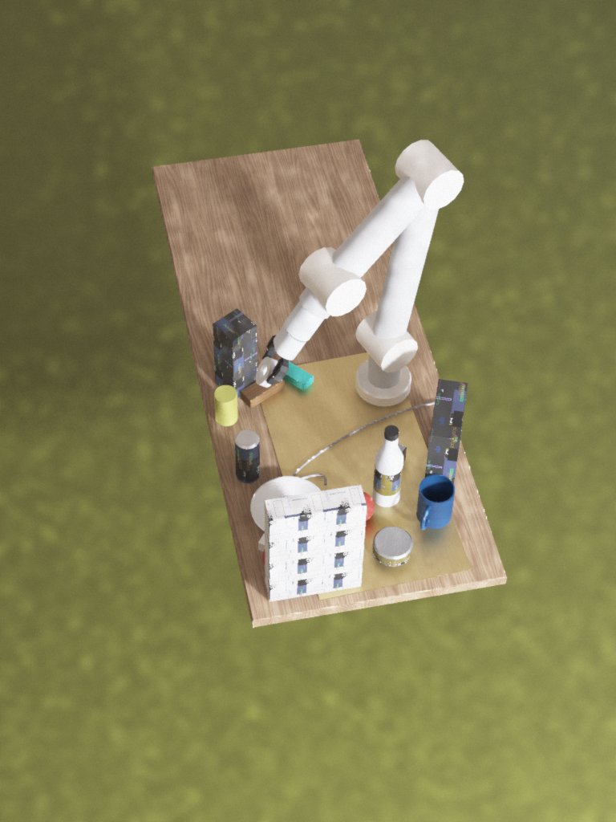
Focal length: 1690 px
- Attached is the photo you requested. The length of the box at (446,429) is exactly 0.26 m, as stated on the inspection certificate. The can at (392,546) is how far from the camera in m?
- 4.59 m
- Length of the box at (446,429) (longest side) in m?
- 0.26 m
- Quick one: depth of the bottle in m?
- 4.59 m
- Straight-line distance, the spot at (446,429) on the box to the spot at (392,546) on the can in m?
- 0.35 m
